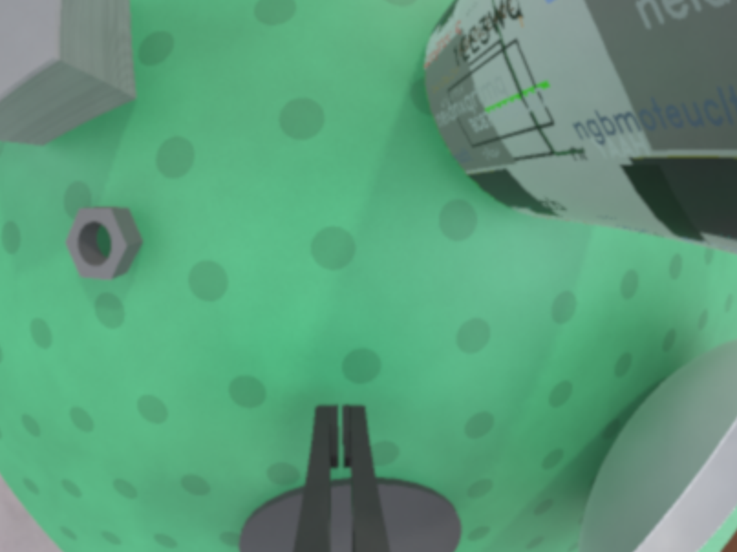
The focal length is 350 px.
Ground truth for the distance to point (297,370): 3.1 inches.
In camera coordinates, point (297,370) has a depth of 3.1 inches.
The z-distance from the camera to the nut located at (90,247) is 2.4 inches.
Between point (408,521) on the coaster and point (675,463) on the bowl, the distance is 3.2 inches.
